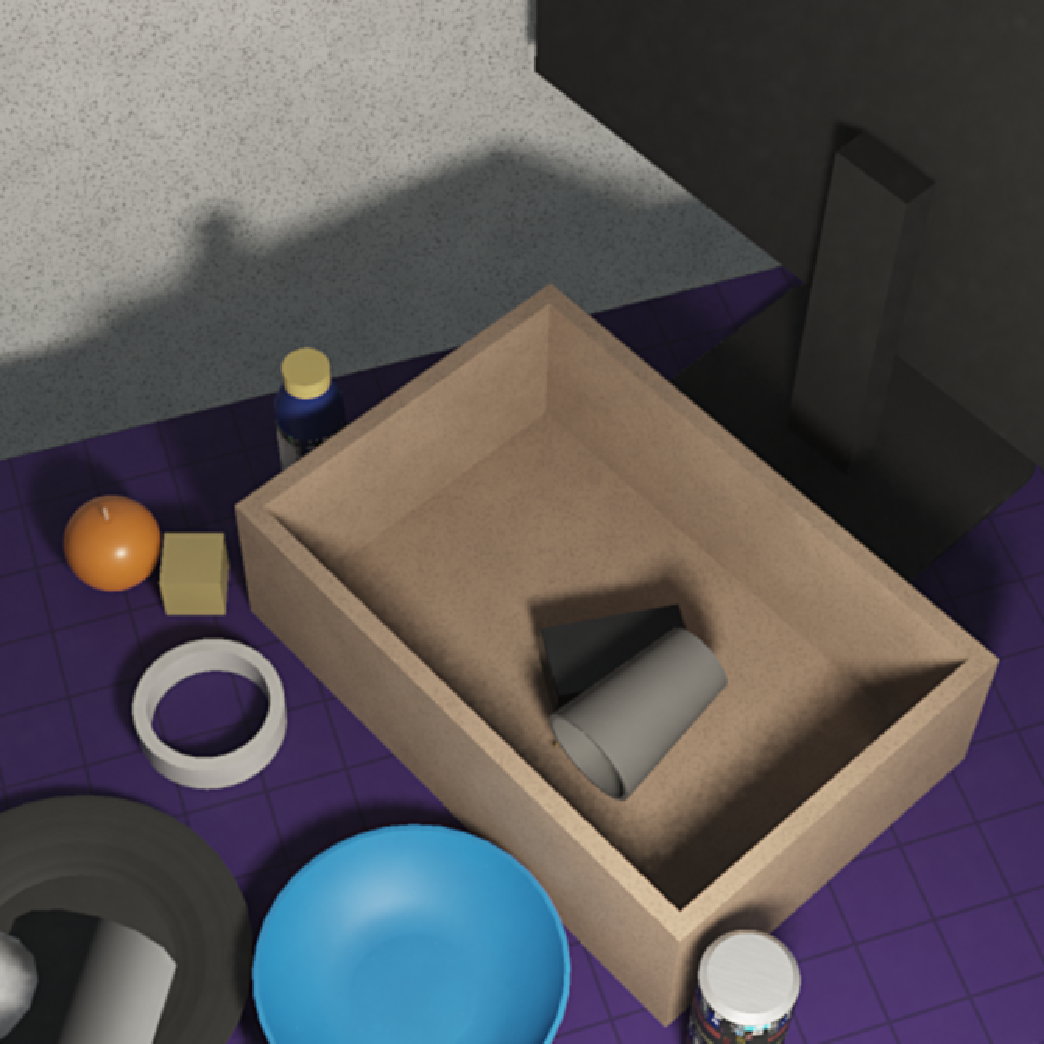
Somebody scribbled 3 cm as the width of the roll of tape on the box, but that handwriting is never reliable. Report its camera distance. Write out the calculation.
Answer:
Real span ≈ 9.1 cm
Edges: (137, 732), (282, 696)
Span in the image = √((282 - 137)² + (732 - 696)²) = 149 px
Focal length ≈ 2320 px
Depth = focal length · real span / span in the image = 2320 · 9.1 / 149 = 141.7 cm
